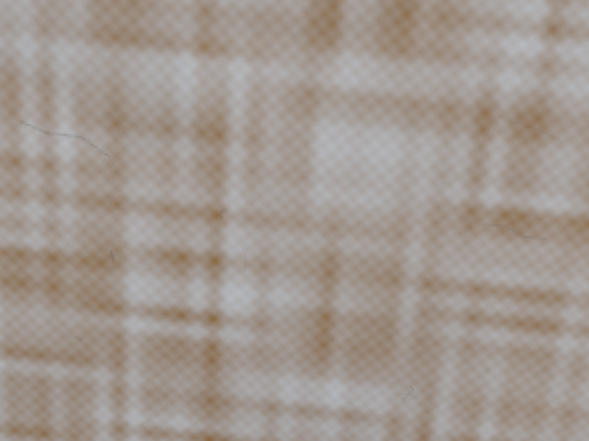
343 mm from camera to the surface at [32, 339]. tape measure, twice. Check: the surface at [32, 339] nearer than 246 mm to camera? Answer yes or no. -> no
